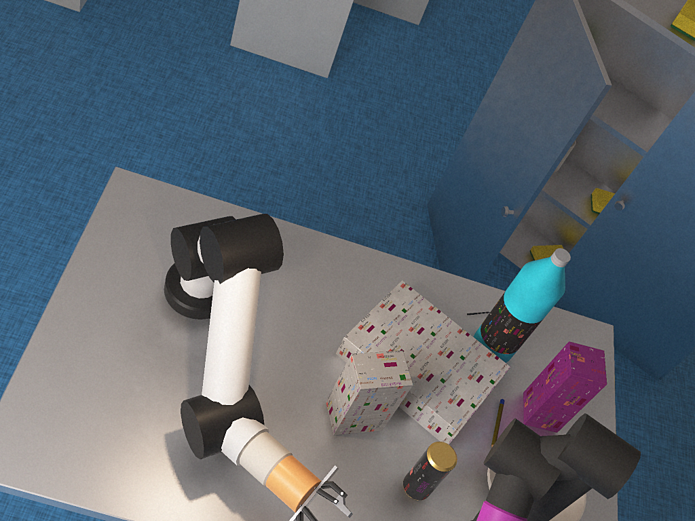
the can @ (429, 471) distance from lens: 1.45 meters
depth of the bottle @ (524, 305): 1.61 meters
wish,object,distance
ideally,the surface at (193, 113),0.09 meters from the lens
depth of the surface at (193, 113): 2.85 meters
